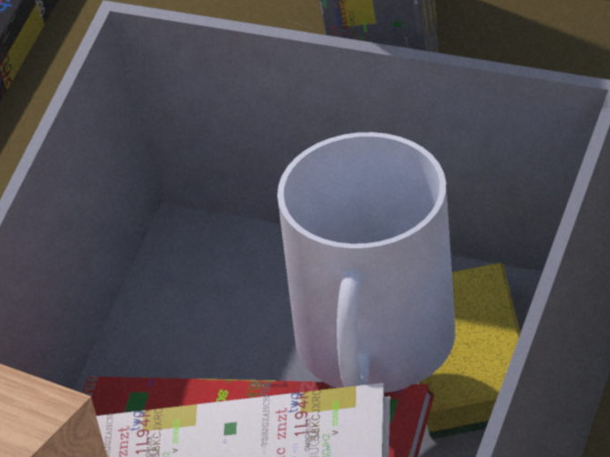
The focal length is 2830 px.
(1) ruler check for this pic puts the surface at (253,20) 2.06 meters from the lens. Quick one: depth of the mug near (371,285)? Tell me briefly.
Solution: That's 1.64 meters.
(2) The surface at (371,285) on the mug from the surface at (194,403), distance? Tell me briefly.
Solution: I get 0.19 meters.
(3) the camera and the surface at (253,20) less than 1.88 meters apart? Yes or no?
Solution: no
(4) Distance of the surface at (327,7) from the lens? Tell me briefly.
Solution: That's 1.78 meters.
